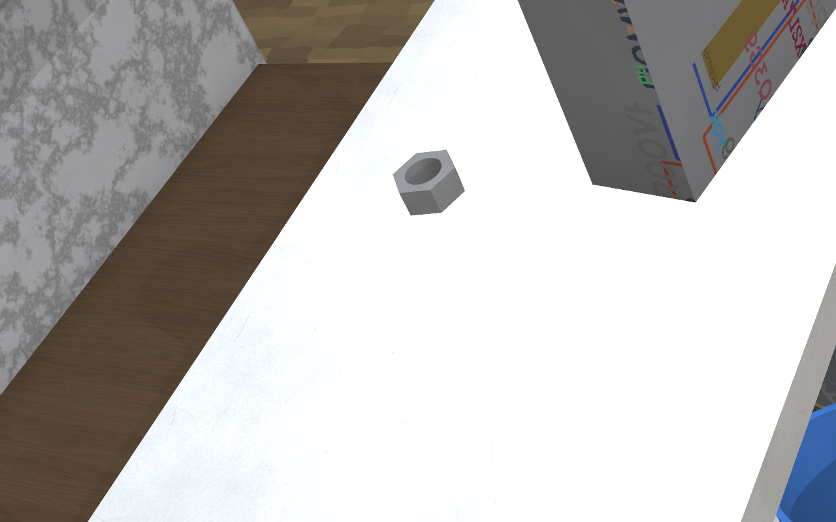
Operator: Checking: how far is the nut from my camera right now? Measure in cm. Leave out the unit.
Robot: 49.6
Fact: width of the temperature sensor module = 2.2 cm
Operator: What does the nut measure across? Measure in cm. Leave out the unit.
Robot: 1.9
